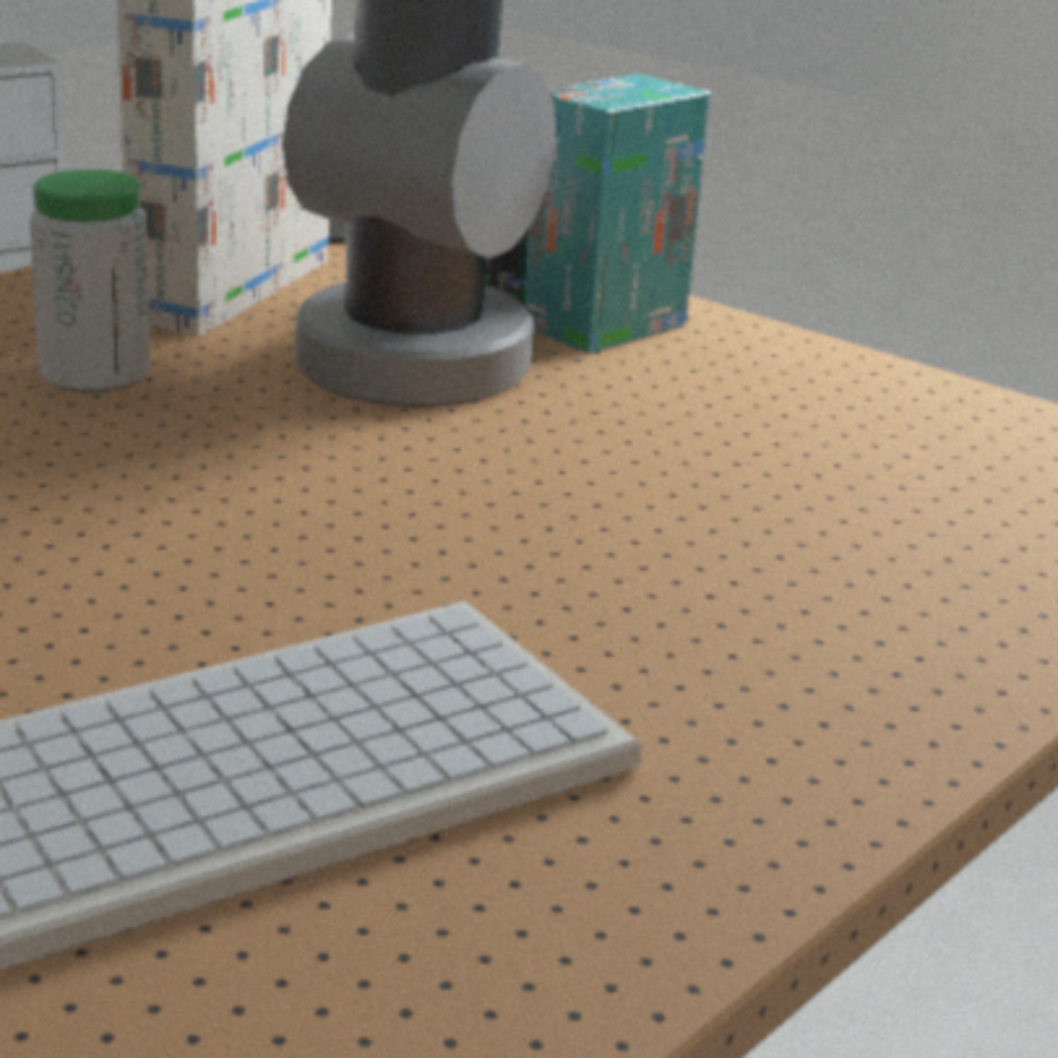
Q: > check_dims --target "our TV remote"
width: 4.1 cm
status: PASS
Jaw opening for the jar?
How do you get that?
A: Depth ≈ 105.8 cm
Edge pixels: (35, 284), (147, 278)
Span in the image = sqrt((147 - 35)^2 + (284 - 278)^2) = 112 px
Focal length ≈ 1850 px
Real span = depth * span in the image / focal length = 105.8 * 112 / 1850 = 6.4 cm
